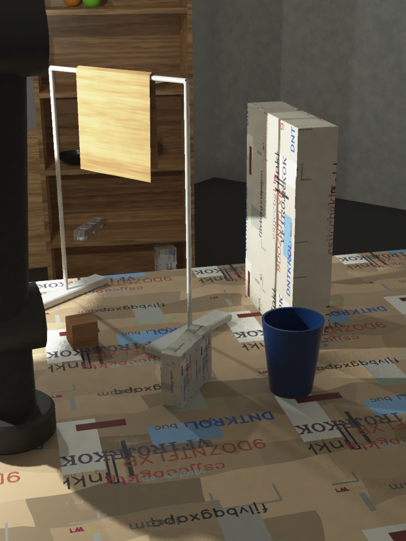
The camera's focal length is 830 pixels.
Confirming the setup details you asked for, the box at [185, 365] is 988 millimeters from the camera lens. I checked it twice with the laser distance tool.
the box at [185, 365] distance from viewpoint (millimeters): 988
